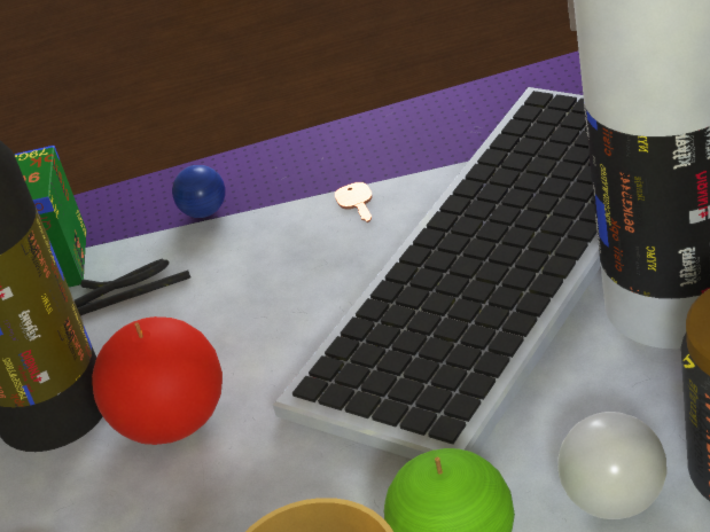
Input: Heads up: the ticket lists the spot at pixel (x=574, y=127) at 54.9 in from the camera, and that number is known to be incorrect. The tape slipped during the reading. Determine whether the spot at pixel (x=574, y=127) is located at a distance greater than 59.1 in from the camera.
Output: no
